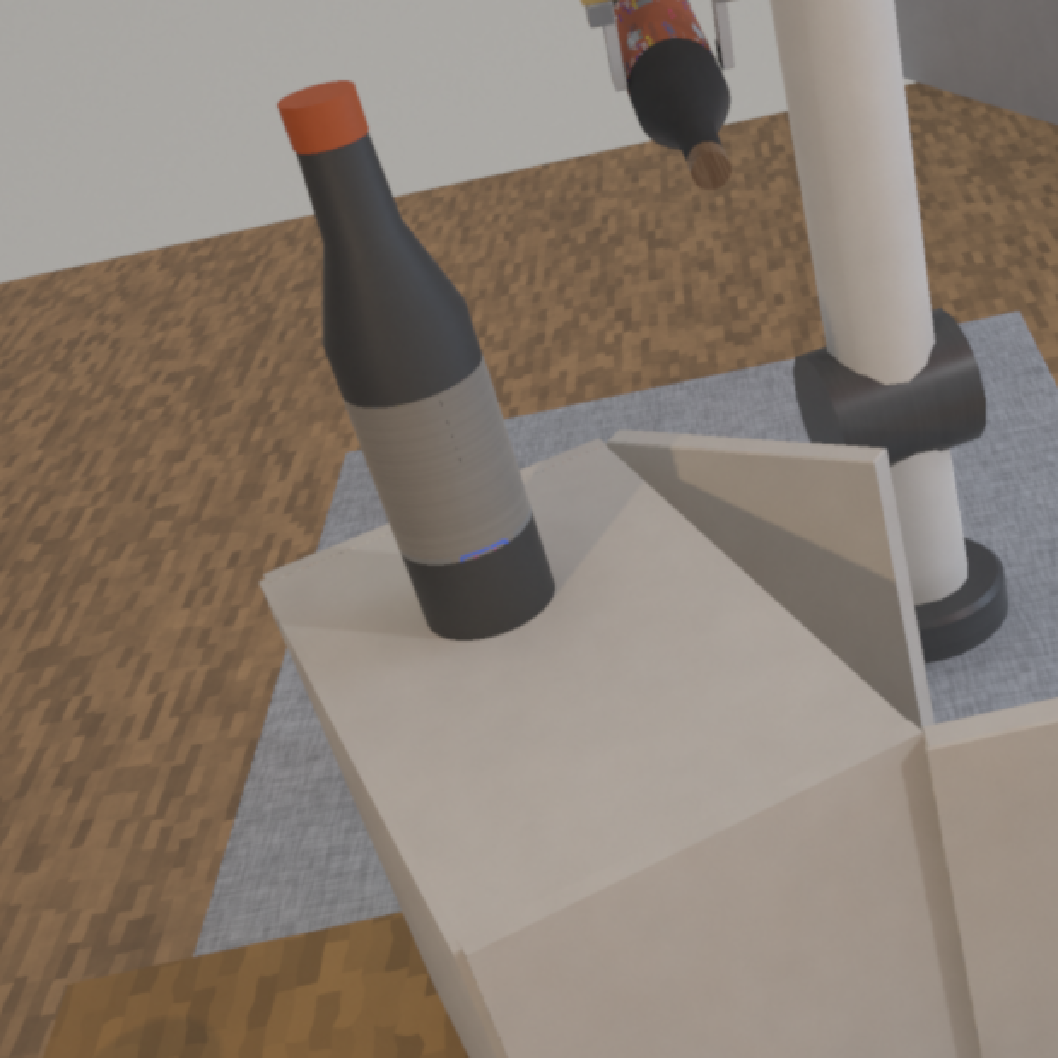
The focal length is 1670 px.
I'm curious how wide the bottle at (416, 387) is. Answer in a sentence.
That'd be about 0.058 m.
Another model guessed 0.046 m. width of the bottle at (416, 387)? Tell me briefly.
Something like 0.058 m.
